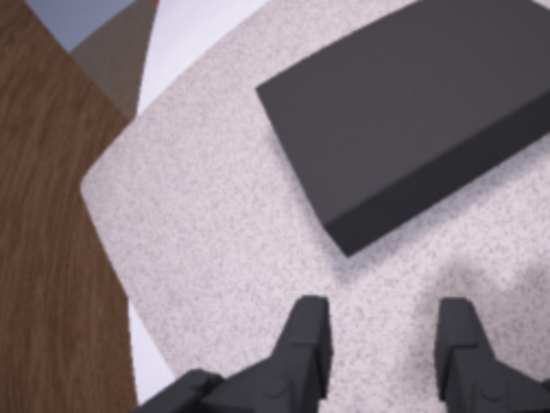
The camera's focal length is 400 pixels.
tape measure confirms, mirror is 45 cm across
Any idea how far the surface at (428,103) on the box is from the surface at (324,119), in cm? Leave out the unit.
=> 4
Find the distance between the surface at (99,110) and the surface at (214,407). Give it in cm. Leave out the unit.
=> 94
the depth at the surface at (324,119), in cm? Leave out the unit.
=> 16
